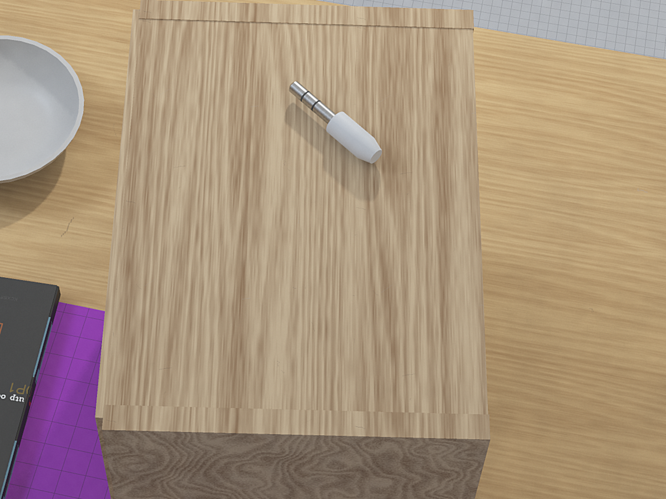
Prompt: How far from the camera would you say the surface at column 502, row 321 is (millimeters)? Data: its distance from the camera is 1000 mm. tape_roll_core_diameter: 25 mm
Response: 1000

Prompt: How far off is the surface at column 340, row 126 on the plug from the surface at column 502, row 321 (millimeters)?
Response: 251

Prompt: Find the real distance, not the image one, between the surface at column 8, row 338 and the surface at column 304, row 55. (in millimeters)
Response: 266

